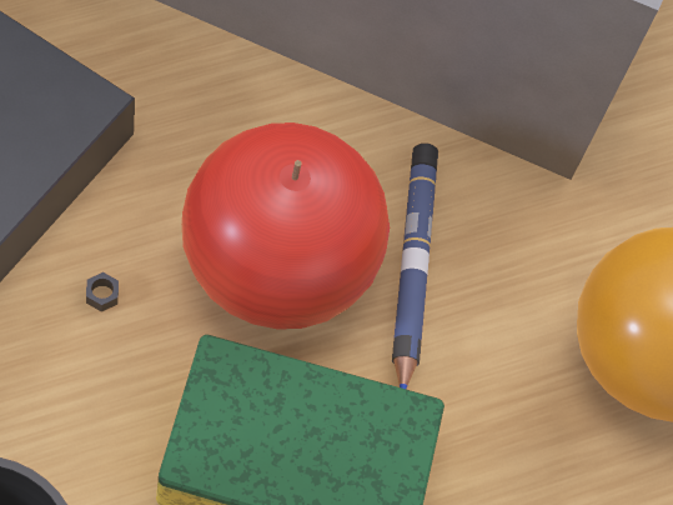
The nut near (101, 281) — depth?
63.6 cm.
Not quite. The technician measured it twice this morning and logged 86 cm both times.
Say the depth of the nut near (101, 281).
86 cm.
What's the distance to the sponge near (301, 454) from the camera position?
79.3 cm.
